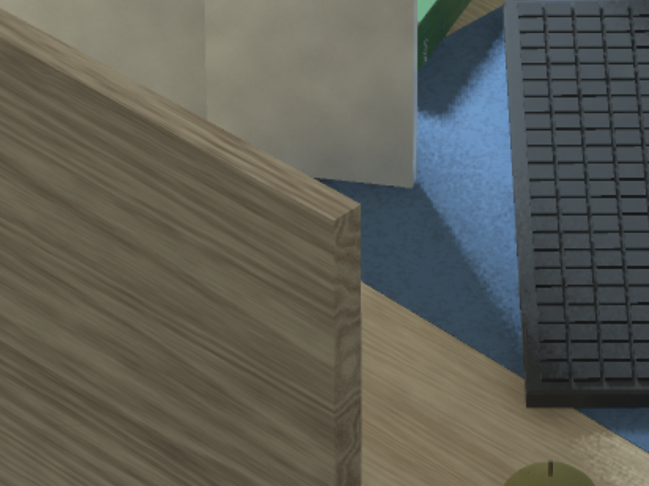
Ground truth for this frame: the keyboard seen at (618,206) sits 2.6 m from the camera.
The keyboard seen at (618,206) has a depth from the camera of 2.6 m.
